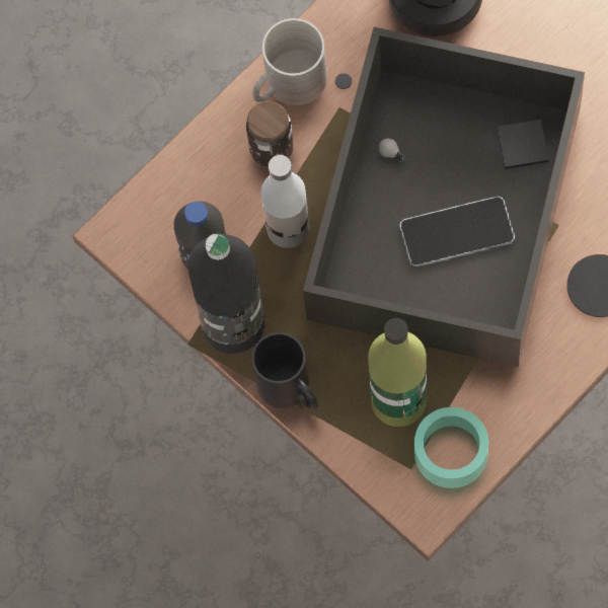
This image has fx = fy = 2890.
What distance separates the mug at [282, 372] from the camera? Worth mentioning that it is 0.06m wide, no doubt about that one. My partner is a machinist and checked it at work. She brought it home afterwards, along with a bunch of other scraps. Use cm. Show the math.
Real size = 6.0 cm (from the question)
Opposite edges: (255, 381), (306, 368)
Size in the image = √((306 - 255)² + (381 - 368)²) = 53 px
Distance = focal length × real size / size in the image = 2890 × 6.0 / 53 = 327.2 cm
